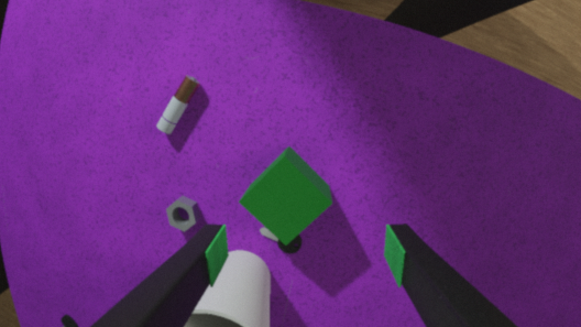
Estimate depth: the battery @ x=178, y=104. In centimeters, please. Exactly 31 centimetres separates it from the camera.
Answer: 31 cm.
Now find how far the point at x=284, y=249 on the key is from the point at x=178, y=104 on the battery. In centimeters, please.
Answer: 18.9 cm.
